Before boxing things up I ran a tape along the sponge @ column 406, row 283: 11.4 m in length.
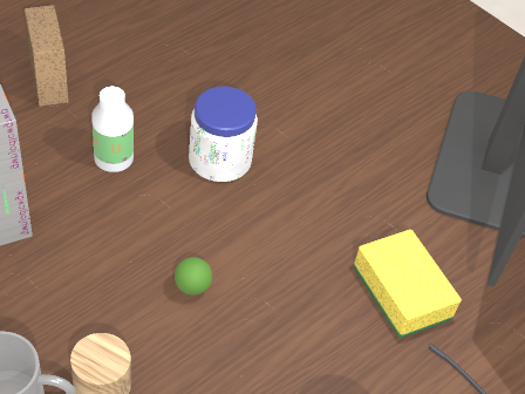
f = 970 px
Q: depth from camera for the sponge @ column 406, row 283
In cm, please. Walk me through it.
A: 11.4 m can't be right, so I'll go by the picture.
Physical size ≈ 11.4 cm
Edges: (379, 239), (434, 325)
Apparent size = sqrt((434 - 379)^2 + (325 - 239)^2) = 102 px
Distance = focal length * physical size / apparent size = 970 * 11.4 / 102 = 108.4 cm
